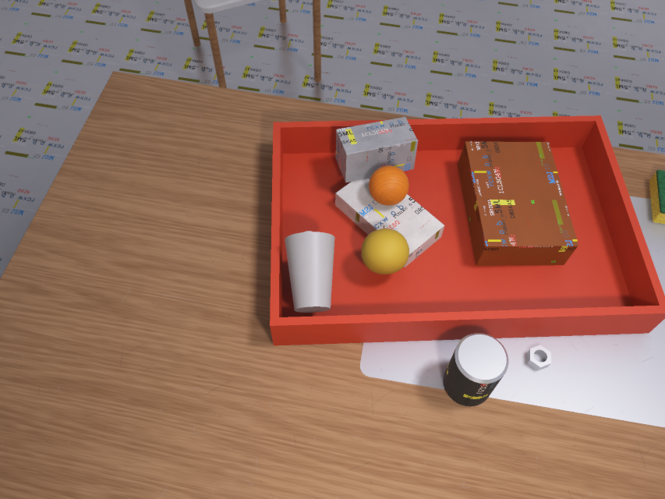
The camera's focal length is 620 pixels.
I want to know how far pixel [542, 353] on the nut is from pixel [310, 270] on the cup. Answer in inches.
15.1 inches.
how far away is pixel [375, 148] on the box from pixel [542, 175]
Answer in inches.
11.7 inches.
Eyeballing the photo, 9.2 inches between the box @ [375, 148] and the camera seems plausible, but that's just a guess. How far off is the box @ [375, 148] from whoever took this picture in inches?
40.8 inches.
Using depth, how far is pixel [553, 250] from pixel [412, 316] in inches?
10.8 inches.
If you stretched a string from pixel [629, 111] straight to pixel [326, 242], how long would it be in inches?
76 inches.
